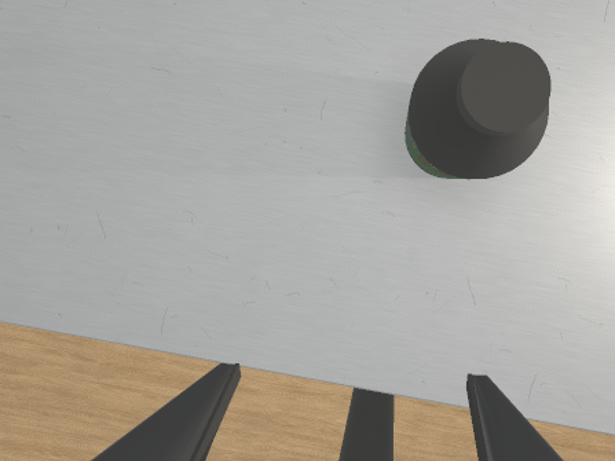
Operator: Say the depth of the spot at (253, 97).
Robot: 325 mm
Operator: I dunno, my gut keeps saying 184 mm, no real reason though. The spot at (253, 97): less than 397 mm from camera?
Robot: yes
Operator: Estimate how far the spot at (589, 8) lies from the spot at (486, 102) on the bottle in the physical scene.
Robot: 213 mm
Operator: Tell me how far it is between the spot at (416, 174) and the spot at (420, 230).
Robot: 40 mm
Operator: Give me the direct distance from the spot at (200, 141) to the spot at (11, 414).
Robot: 1213 mm
